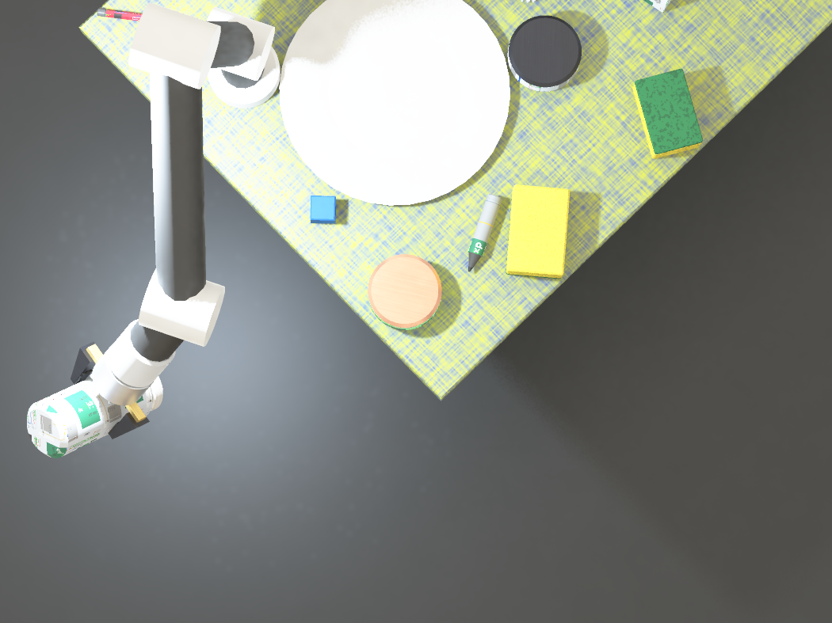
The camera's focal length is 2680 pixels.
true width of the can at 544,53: 0.08 m
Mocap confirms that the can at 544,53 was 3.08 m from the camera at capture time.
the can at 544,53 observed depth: 3.08 m
